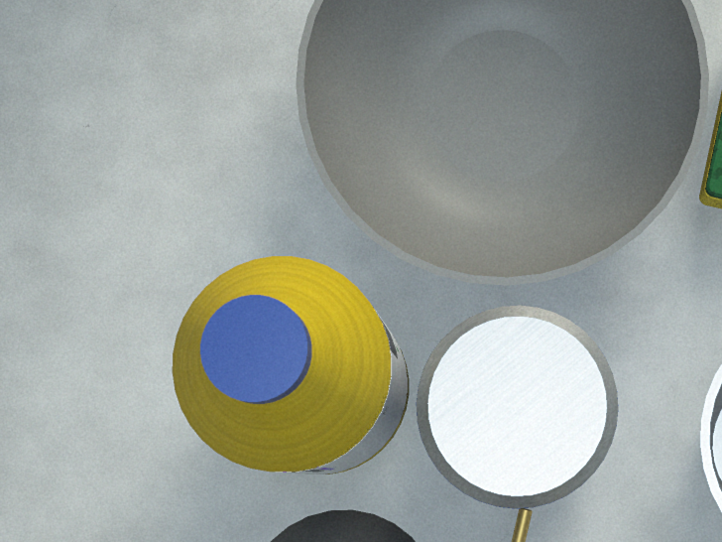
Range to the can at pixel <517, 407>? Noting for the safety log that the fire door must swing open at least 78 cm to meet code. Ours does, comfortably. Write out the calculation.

Actual size: about 6.5 cm
Edge pixels: (446, 335), (588, 478)
Size in the image = sqrt((588 - 446)^2 + (478 - 335)^2) = 202 px
Focal length: about 1840 px
Distance = focal length * actual size / size in the image = 1840 * 6.5 / 202 = 59.2 cm
